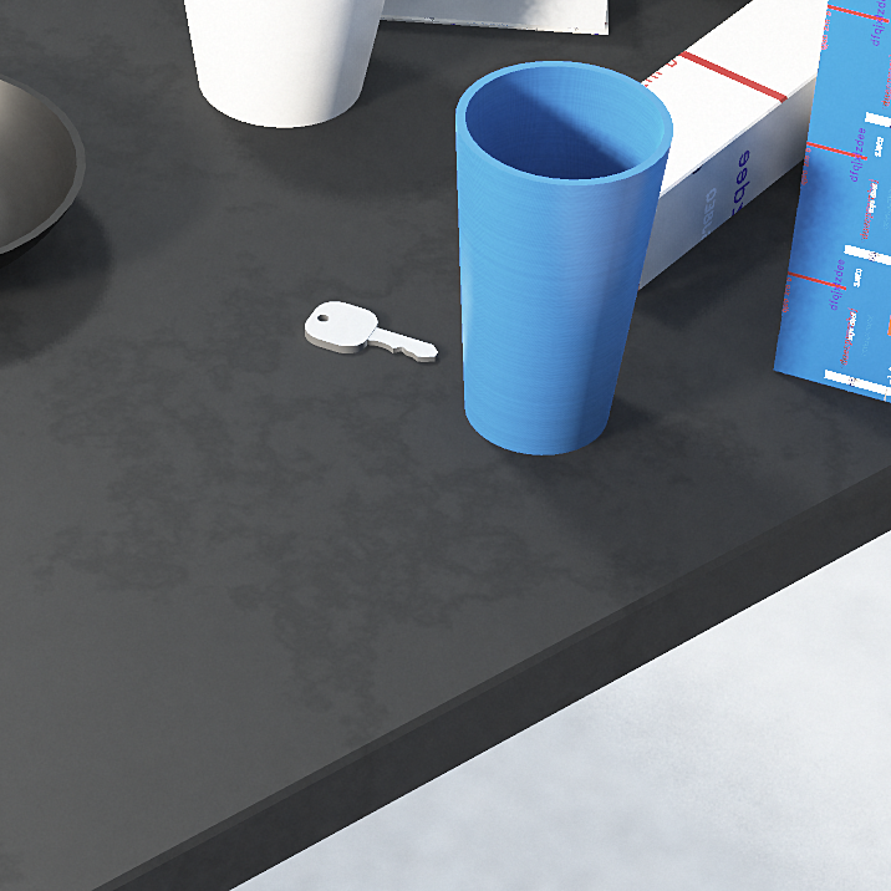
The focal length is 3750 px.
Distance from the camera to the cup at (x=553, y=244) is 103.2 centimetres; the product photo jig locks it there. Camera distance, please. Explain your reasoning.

Depth = 103.2 cm (as stated)
There's nothing to calculate: the depth is 103.2 cm.
